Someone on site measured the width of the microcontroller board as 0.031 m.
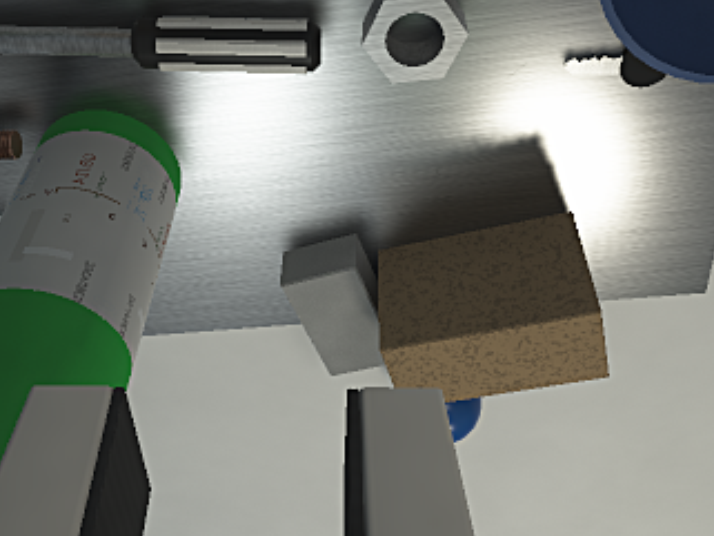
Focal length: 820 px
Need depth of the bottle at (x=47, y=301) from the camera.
0.251 m
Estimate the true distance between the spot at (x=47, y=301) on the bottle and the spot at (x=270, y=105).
0.123 m
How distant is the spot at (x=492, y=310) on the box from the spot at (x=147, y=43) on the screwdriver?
0.166 m
